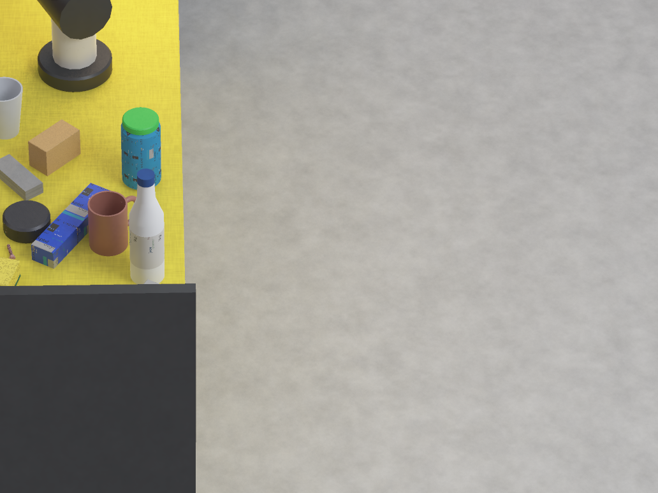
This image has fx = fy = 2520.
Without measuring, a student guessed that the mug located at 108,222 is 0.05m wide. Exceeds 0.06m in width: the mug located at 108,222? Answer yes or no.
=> Yes
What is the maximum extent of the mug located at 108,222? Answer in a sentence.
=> I'd put the mug located at 108,222 at 0.11m.
